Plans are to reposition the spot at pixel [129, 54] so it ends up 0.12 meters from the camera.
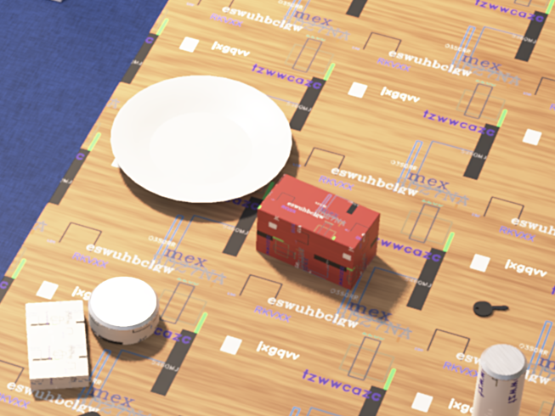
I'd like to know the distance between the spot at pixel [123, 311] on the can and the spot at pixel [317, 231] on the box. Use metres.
0.25 meters.
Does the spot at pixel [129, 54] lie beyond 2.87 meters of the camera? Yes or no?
Yes.
